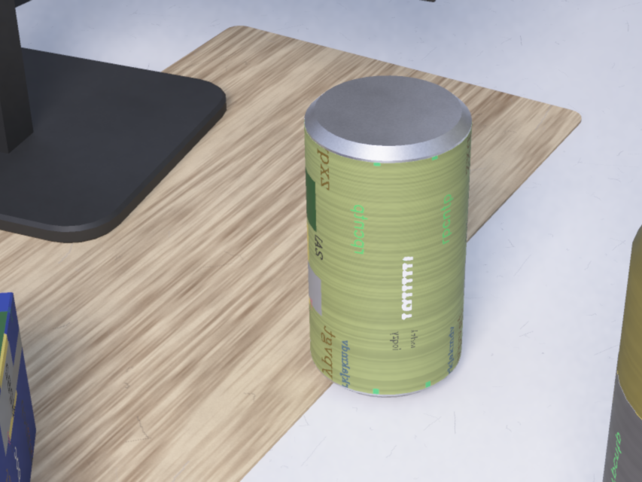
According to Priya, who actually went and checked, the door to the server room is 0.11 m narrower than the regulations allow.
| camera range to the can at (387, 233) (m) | 0.554 |
